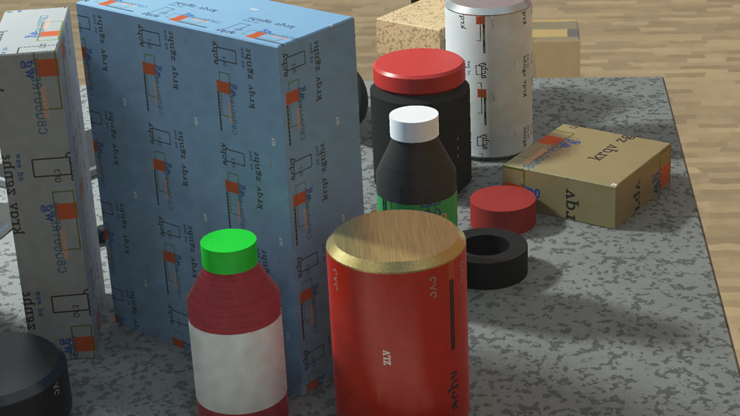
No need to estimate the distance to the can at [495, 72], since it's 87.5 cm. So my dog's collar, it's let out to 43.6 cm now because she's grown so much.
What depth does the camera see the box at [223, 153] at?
64.5 cm
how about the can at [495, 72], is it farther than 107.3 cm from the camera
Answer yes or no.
No
